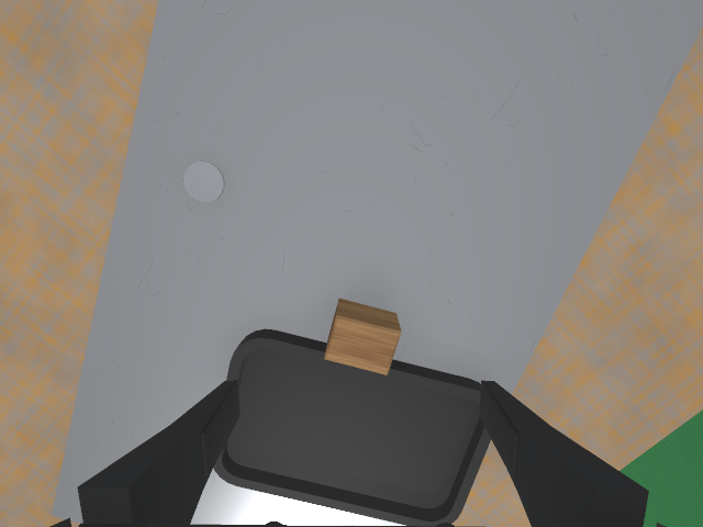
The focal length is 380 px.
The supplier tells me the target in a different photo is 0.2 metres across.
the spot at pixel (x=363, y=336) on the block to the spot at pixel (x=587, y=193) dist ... 0.159 metres.
